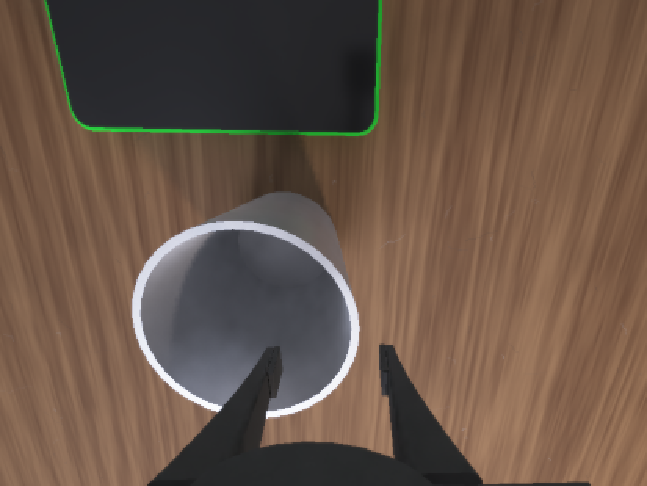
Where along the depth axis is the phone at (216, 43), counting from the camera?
around 22.4 cm
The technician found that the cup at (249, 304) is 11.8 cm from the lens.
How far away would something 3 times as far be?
35.4 cm
